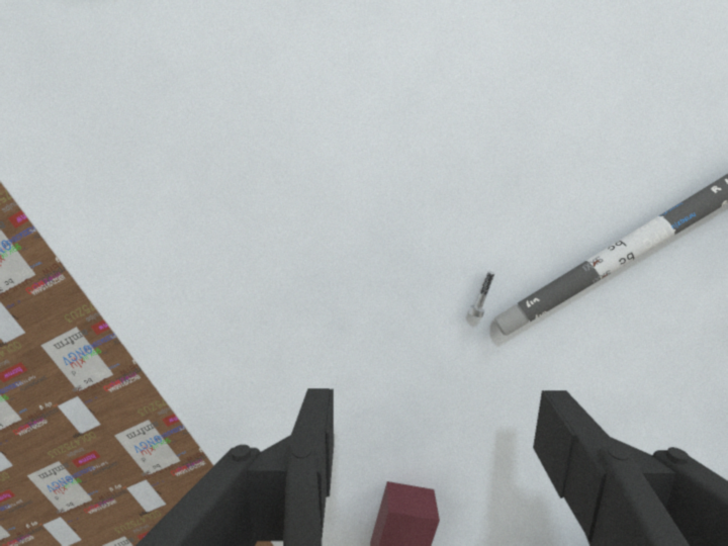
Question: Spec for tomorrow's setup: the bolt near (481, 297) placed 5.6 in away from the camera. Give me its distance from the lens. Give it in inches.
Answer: 6.7 in

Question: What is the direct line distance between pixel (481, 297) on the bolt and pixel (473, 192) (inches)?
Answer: 1.6 in

